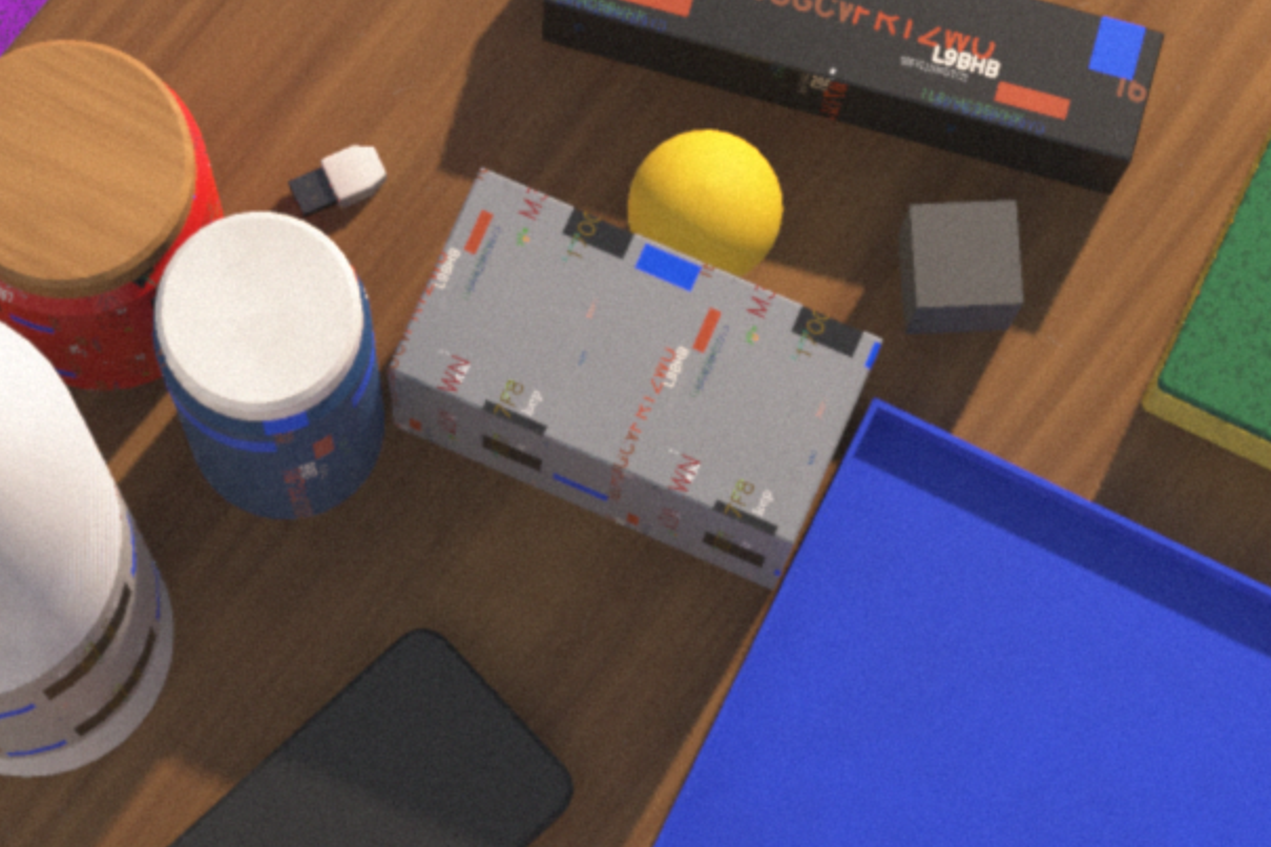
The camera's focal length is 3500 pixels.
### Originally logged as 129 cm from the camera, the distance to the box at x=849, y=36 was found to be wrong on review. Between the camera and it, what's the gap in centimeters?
Roughly 107.8 cm

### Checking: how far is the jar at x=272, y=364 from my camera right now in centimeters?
Roughly 95 cm

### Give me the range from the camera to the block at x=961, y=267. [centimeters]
Roughly 107 cm

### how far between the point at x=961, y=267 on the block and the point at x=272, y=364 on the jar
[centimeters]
Roughly 23.8 cm

